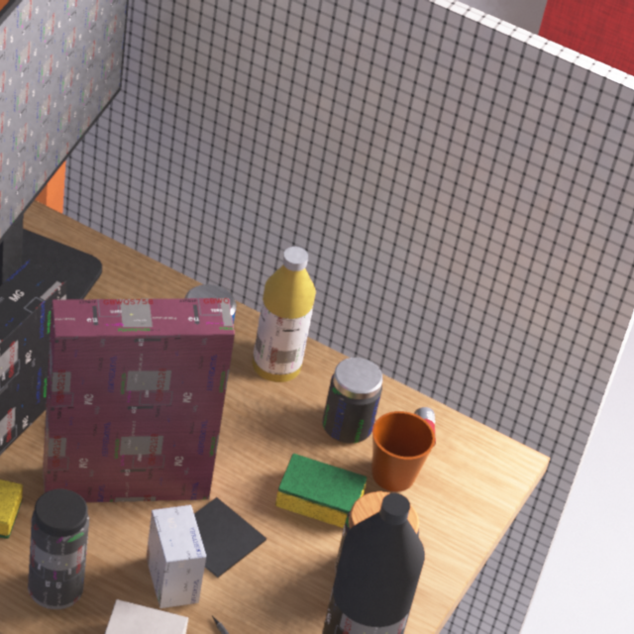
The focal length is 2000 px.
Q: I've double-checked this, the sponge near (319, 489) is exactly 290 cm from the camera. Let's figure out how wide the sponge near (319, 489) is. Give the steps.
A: Depth ≈ 290.0 cm (given)
Edge pixels: (282, 478), (354, 501)
Span in the image = √((354 − 282)² + (501 − 478)²) = 76 px
Real span = depth × span in the image / focal length = 290.0 × 76 / 2000 = 11.0 cm
